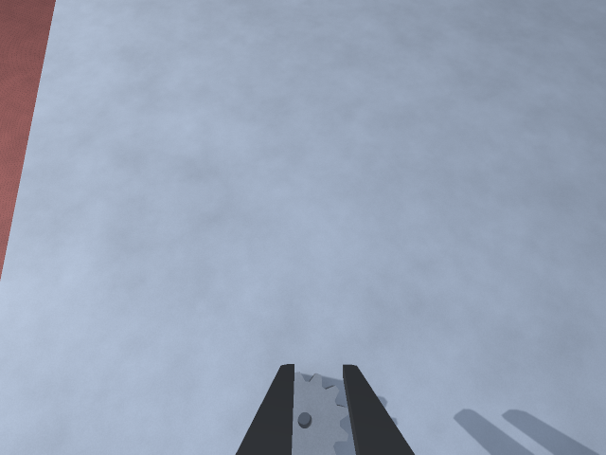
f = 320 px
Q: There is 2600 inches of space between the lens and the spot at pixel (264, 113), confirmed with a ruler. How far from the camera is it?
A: That 2600 inches doesn't fit this picture. I'd estimate 12.5 inches.
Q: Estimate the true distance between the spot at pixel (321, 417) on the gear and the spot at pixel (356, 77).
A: 12.4 inches
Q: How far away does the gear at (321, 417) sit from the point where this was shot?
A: 7.4 inches
